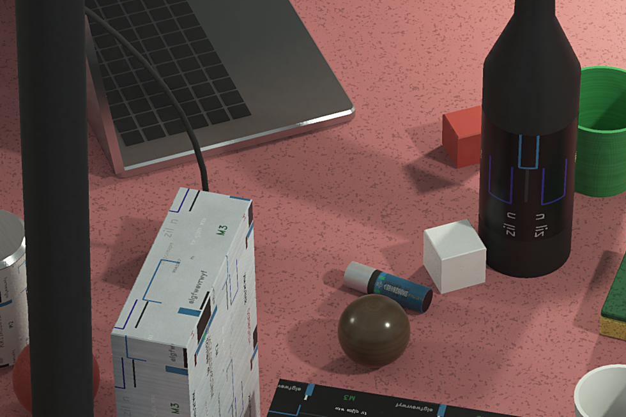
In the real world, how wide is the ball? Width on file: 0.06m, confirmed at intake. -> 0.06m
